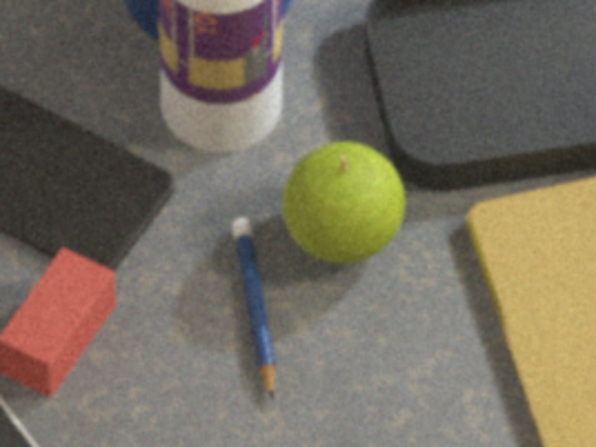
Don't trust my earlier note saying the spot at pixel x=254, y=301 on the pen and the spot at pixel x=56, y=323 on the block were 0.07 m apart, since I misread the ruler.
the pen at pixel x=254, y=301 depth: 2.78 m.
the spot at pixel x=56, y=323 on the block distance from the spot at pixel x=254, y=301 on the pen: 0.1 m.
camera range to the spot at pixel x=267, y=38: 2.78 m.
